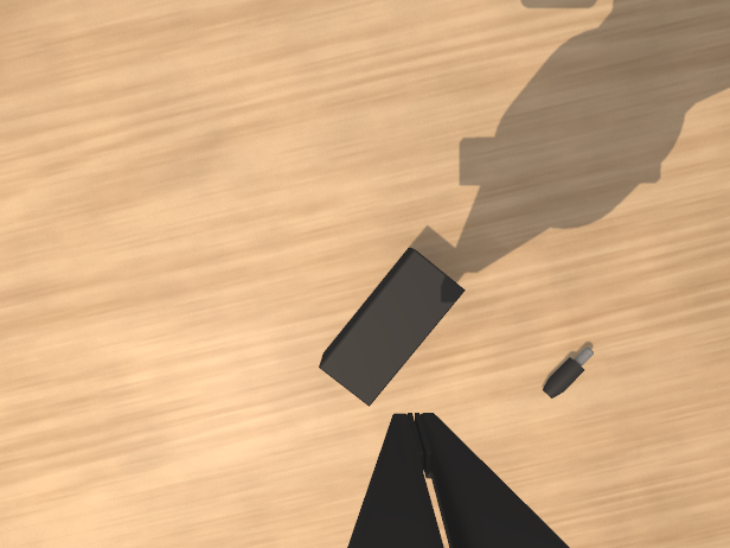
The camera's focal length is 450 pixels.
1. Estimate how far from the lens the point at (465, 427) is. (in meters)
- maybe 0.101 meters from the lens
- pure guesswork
Roughly 0.266 m
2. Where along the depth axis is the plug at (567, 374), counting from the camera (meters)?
Roughly 0.253 m
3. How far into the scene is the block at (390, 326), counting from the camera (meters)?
Roughly 0.229 m
